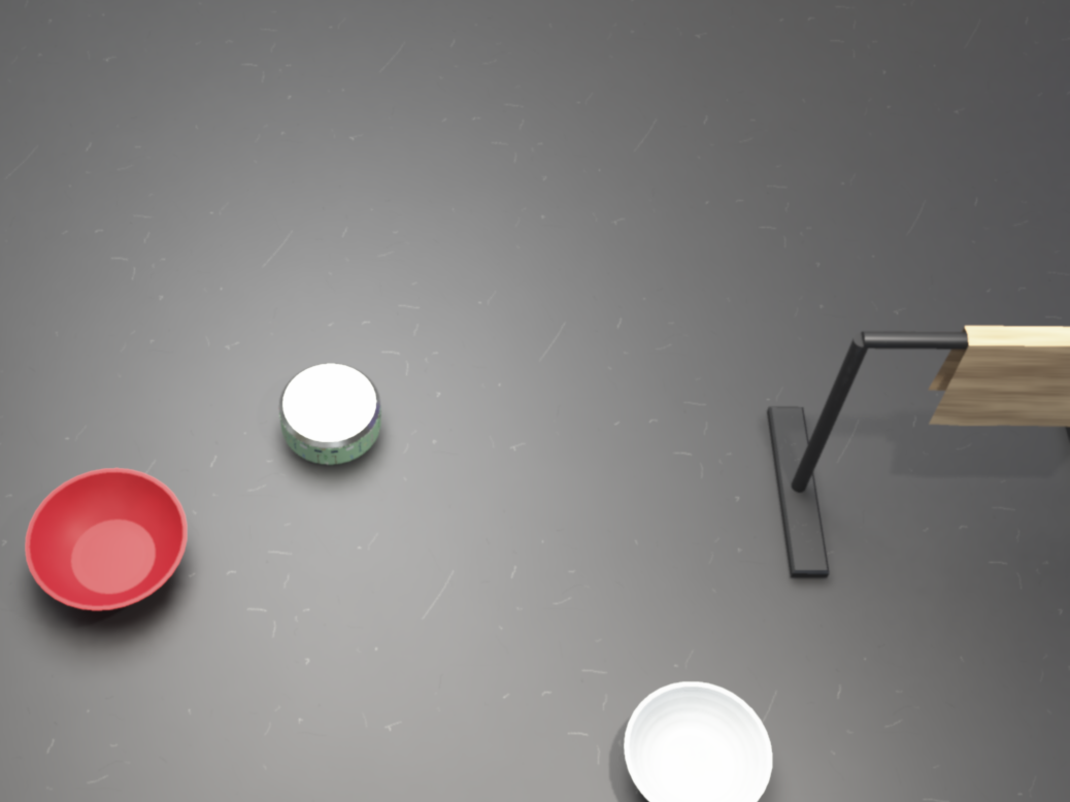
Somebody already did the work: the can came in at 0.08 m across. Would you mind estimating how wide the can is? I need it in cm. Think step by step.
Real size ≈ 8.0 cm (from the question)
There's nothing to calculate: the width is 8.0 cm.
